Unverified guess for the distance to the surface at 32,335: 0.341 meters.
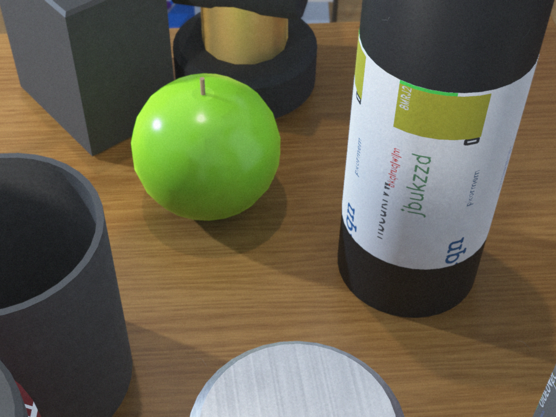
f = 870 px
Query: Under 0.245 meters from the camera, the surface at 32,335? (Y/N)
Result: N
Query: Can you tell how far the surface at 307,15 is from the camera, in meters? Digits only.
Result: 2.153
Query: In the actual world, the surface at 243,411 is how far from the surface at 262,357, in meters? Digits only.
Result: 0.022
